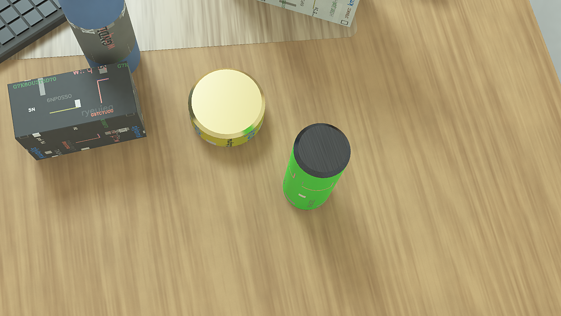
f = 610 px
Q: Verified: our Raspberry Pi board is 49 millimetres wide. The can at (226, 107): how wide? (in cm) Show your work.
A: Depth ≈ 67.1 cm
Endpoints: (188, 107), (264, 107)
Size in pixels = 264 − 188 = 76 px
True size = depth × size in pixels ÷ focal length = 67.1 × 76 ÷ 610 = 8.4 cm
